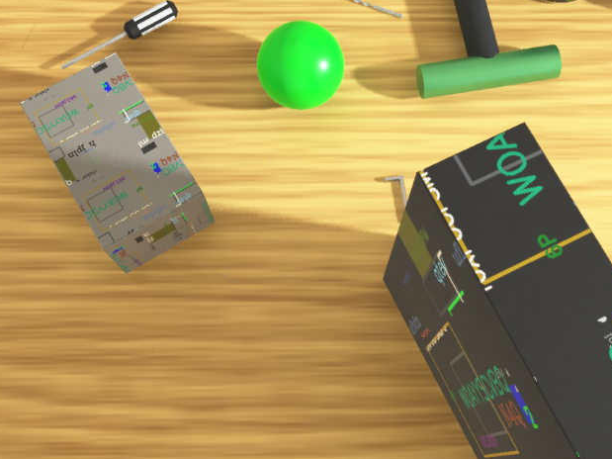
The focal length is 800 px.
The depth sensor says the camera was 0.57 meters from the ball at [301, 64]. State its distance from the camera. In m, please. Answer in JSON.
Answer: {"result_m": 0.57}
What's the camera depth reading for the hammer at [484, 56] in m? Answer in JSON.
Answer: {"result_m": 0.612}
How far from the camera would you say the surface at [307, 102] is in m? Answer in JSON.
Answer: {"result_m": 0.589}
